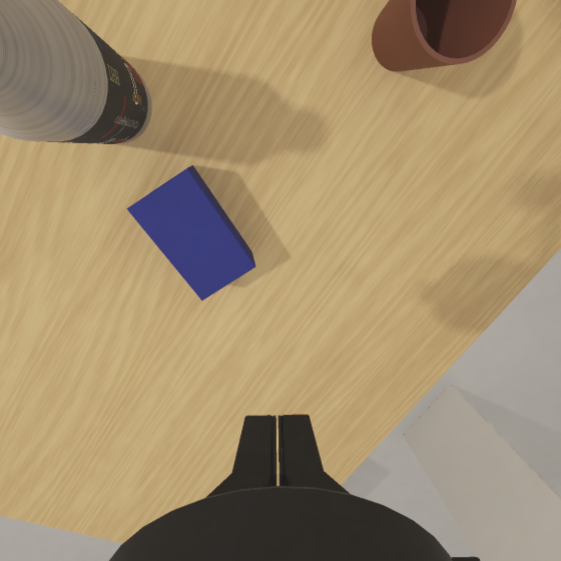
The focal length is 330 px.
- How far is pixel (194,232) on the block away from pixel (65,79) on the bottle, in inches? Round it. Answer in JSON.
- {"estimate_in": 5}
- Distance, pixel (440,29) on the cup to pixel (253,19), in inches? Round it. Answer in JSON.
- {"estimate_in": 5}
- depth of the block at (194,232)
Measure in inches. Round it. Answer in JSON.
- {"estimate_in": 10}
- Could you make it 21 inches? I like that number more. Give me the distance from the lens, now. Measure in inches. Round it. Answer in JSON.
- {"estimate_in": 10}
